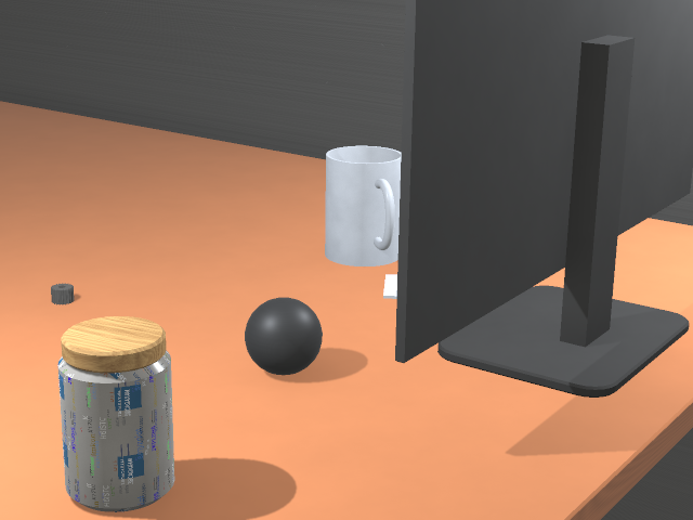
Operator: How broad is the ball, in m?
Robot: About 0.065 m.
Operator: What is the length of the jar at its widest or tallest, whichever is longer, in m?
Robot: About 0.132 m.
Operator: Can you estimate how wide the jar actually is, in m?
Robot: About 0.073 m.
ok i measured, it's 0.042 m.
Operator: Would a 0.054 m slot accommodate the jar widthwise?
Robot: Yes.
